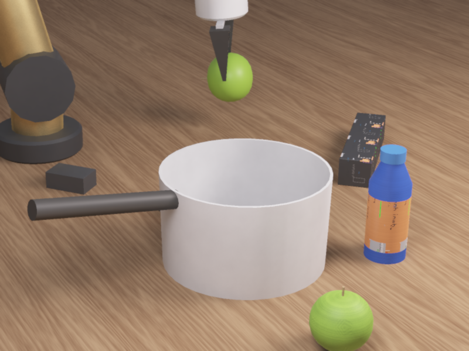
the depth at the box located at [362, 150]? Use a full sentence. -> The distance from the camera to the box located at [362, 150] is 138.8 centimetres.
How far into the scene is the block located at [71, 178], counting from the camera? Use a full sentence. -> Along the camera's viewing axis, the block located at [71, 178] is 133 centimetres out.
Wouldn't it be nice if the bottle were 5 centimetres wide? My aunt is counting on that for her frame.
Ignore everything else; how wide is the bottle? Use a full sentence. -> The bottle measures 4.9 centimetres across.
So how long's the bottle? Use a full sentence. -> The true length of the bottle, not its pixel size, is 14.3 centimetres.
